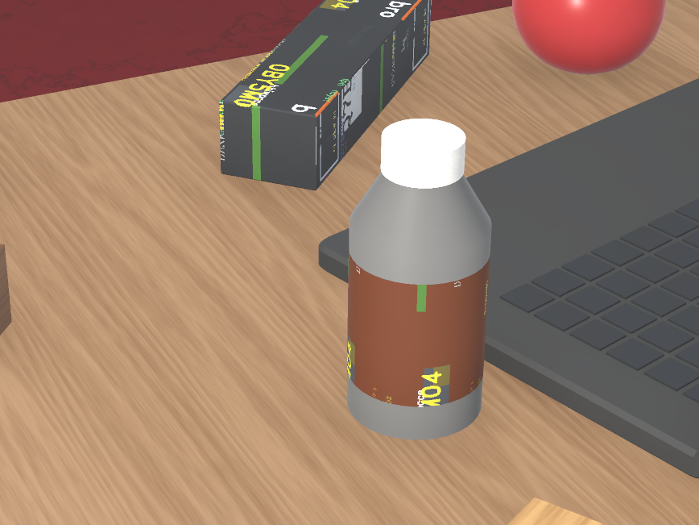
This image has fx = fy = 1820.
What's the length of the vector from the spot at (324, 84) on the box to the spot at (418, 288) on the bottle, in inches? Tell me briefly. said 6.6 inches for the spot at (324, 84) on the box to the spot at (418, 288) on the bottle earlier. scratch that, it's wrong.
approx 9.5 inches
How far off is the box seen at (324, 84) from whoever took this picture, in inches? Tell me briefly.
34.1 inches or so.
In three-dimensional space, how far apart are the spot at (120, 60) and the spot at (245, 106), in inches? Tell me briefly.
~90.1 inches
